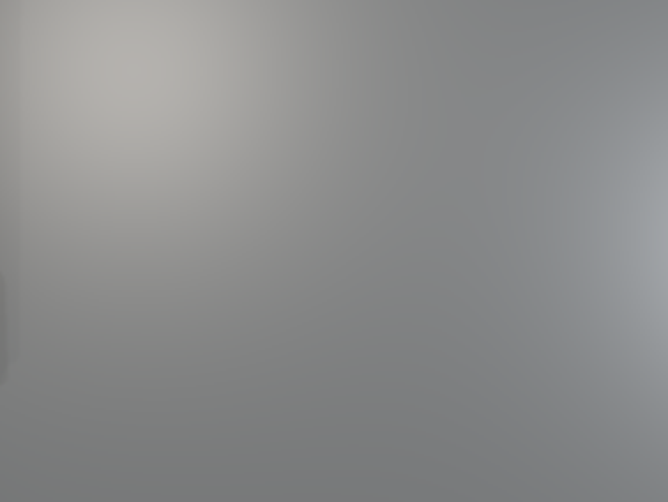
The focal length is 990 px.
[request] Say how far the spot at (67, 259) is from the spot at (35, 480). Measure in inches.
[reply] 1.9 inches
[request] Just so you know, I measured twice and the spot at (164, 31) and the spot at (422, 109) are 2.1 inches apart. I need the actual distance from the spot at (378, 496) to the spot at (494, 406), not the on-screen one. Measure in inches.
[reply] 1.2 inches
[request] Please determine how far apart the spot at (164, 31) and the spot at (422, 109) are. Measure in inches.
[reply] 2.1 inches
